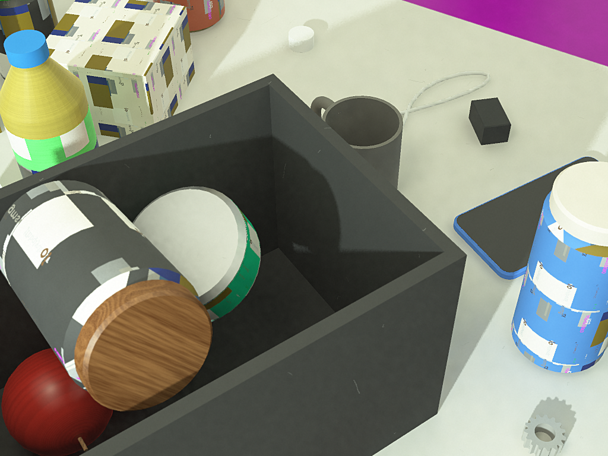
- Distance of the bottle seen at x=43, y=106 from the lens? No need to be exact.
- Its depth is about 26 in.
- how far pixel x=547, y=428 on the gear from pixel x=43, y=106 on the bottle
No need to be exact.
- Straight line: 17 in.
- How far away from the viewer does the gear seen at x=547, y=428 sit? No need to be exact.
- I'd say 23 in.
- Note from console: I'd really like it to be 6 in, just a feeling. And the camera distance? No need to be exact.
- Depth: 23 in.
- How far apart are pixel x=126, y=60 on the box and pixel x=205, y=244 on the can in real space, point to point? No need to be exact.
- The distance is about 11 in.
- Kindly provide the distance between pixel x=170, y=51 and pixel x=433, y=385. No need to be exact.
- About 16 in, straight-line.
